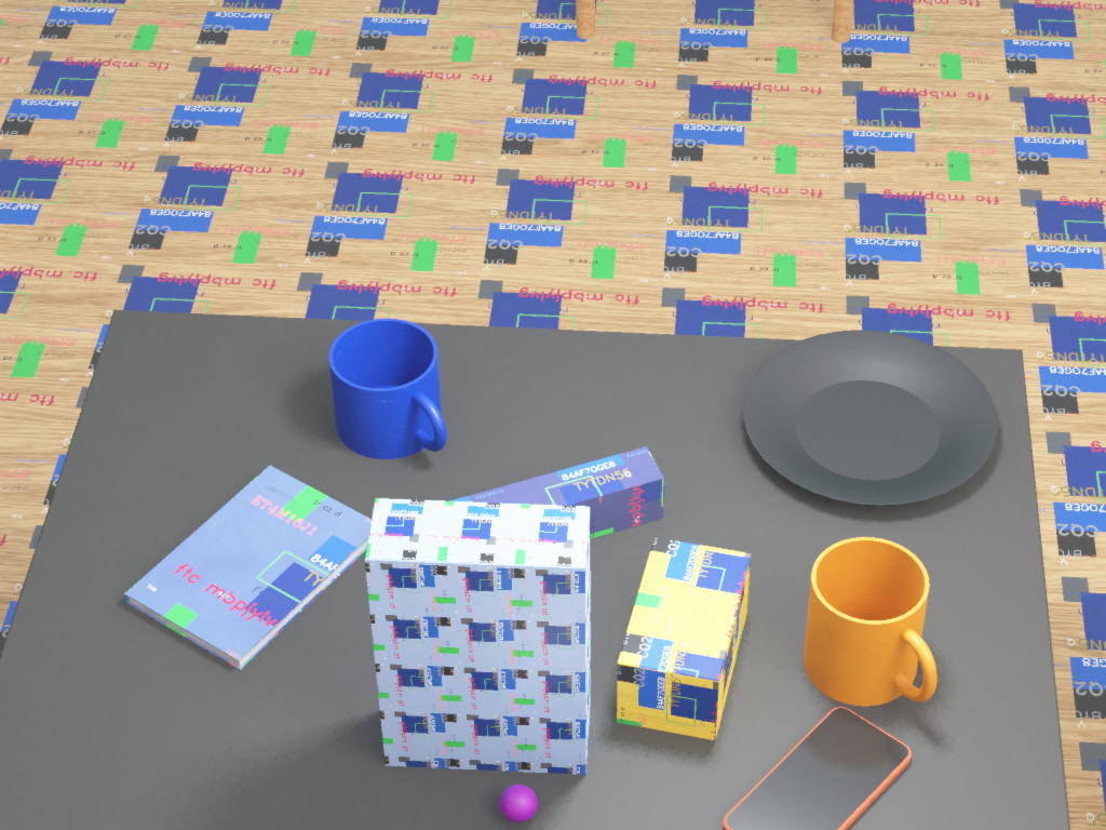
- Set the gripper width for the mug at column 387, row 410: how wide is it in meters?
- 0.1 m
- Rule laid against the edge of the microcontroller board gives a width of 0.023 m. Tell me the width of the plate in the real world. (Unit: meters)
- 0.2 m
